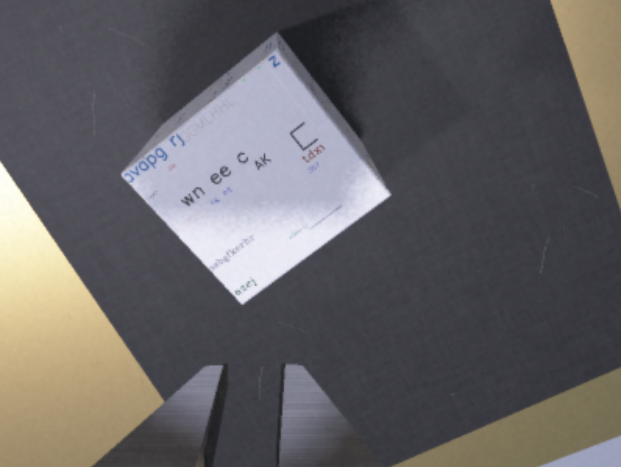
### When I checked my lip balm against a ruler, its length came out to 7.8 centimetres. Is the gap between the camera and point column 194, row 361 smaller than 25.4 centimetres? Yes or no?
No.

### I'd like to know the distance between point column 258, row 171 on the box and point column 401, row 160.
11.7 centimetres.

